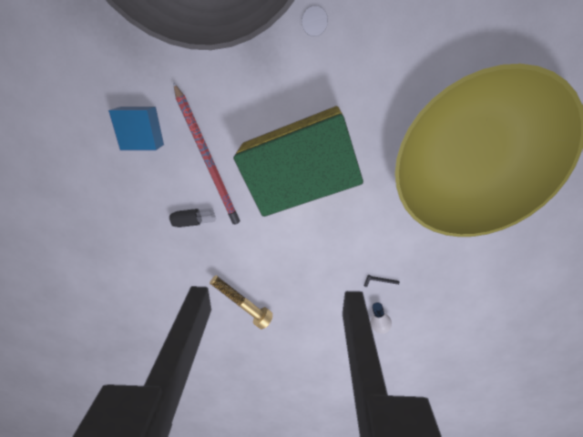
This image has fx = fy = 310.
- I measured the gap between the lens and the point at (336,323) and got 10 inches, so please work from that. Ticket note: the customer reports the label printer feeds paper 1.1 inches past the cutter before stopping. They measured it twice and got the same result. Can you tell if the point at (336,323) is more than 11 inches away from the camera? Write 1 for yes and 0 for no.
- 0
